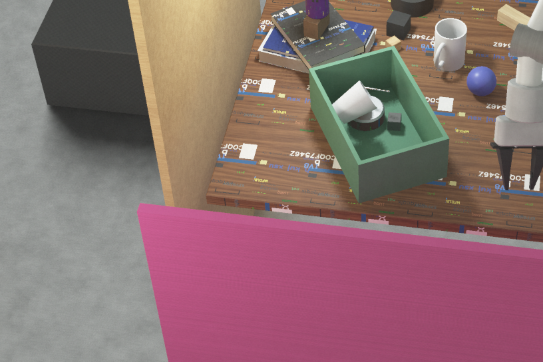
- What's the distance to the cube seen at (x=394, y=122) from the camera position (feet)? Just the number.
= 8.9
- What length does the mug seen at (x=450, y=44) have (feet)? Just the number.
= 0.4
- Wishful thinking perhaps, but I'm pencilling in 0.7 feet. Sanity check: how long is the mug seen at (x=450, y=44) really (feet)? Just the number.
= 0.4
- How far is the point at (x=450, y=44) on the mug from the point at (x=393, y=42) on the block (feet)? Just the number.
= 0.5
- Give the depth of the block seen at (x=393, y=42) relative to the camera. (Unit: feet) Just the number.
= 9.5
